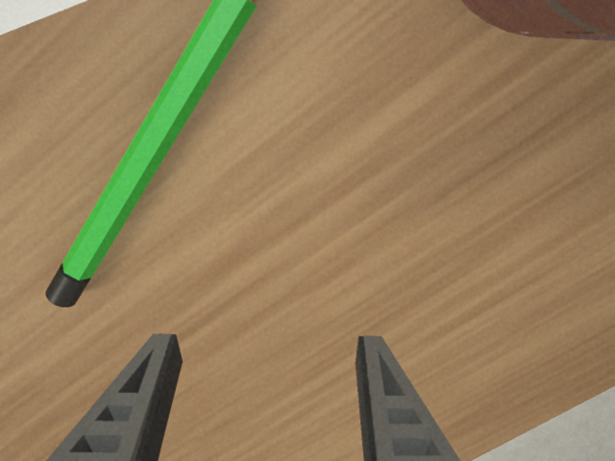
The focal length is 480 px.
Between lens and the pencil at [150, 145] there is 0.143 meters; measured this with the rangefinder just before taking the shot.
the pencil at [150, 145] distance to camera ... 0.143 meters
